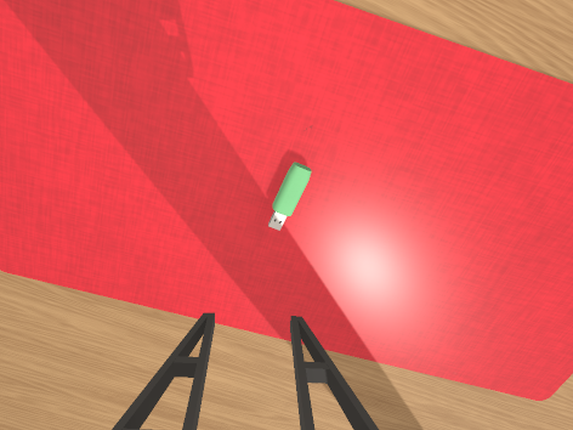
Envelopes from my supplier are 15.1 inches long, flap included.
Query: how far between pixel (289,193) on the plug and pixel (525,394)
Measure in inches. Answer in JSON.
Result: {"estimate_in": 11}
